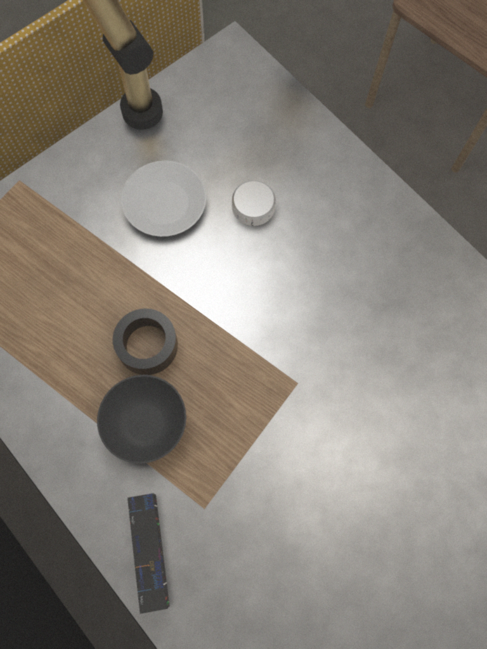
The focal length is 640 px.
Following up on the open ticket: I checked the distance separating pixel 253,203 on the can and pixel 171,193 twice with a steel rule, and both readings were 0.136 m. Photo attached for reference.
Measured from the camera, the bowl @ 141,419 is 0.913 m away.
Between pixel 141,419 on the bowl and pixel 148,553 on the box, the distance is 0.182 m.
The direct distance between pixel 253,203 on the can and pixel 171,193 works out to 0.136 m.
